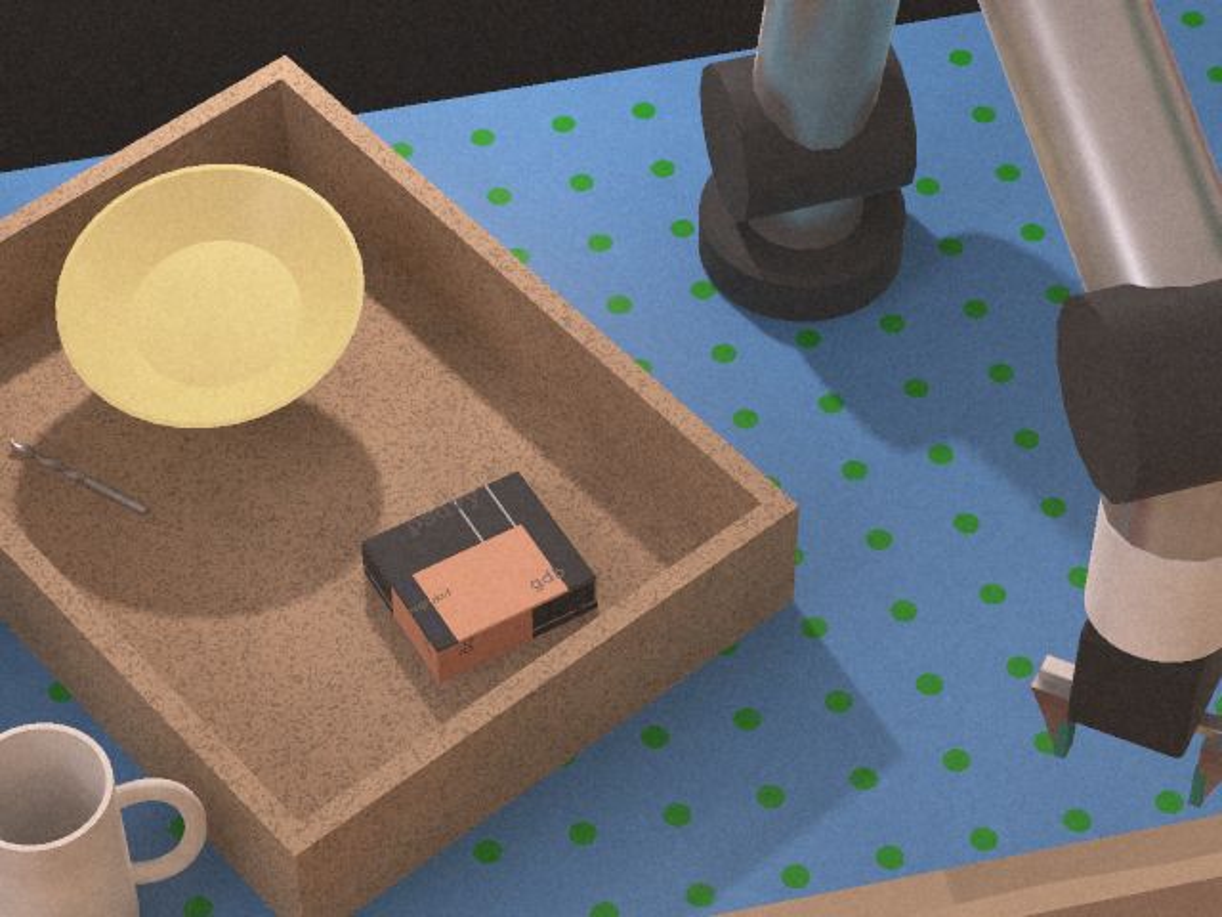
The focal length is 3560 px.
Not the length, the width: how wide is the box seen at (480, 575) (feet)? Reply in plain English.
The physical width of the box seen at (480, 575) comes out to 0.3 feet.
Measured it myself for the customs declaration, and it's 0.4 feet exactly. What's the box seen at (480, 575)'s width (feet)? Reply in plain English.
In reality, the box seen at (480, 575) is 0.4 feet wide.
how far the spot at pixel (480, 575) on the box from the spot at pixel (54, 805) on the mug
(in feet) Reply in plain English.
Going straight from the spot at pixel (480, 575) on the box to the spot at pixel (54, 805) on the mug covers 1 foot.
